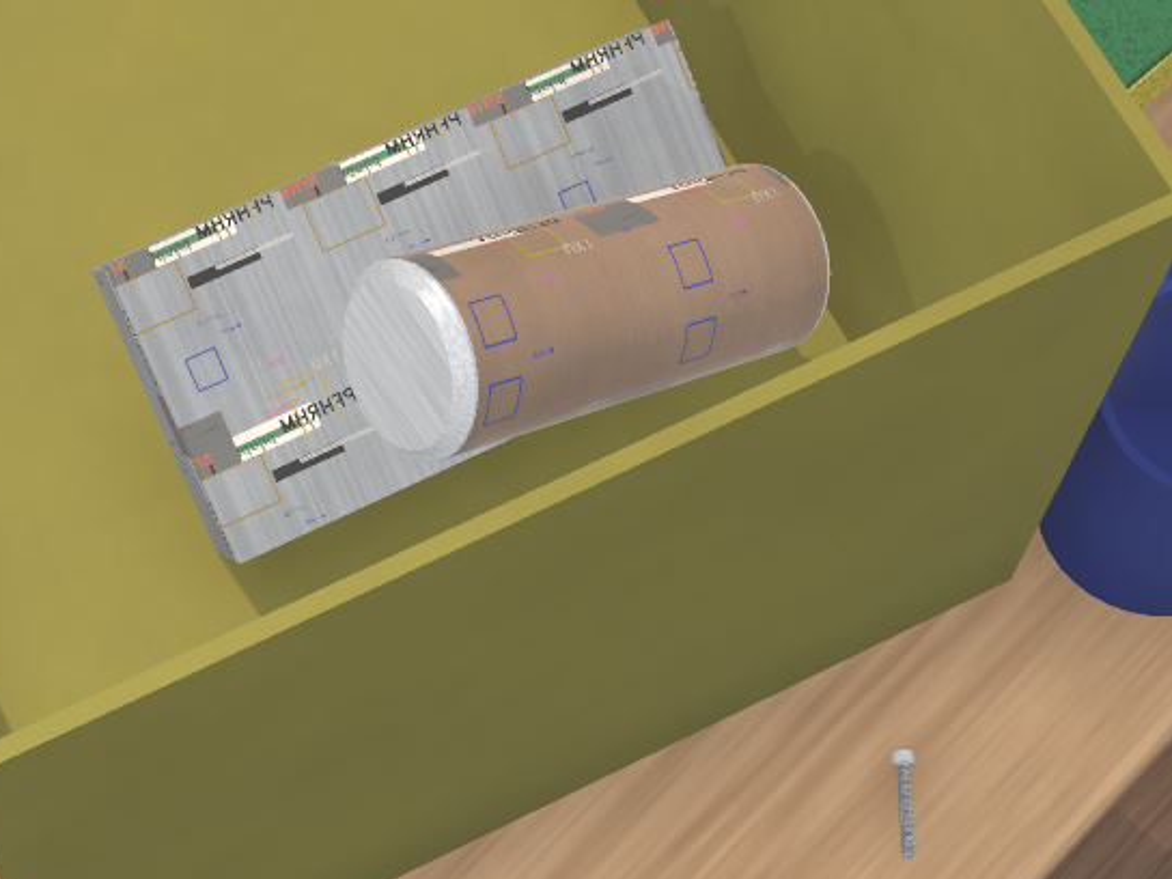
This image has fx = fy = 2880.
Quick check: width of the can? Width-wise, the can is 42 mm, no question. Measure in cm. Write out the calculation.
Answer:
Actual size: about 4.2 cm (your figure)
There's nothing to calculate: the width is 4.2 cm.
